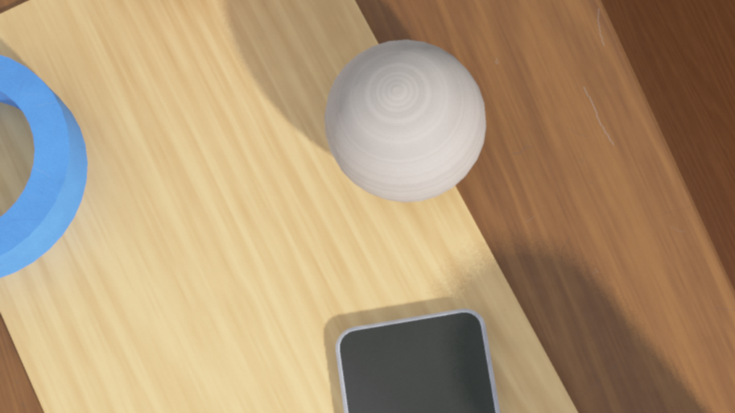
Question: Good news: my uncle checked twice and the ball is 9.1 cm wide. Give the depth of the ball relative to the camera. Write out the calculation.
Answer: Real span = 9.1 cm (given)
Opposite edges: (347, 63), (461, 178)
Span in pixels = sqrt((461 - 347)^2 + (178 - 63)^2) = 162 px
Focal length: about 1220 px
Distance from the camera = focal length * real span / span in pixels = 1220 * 9.1 / 162 = 68.5 cm
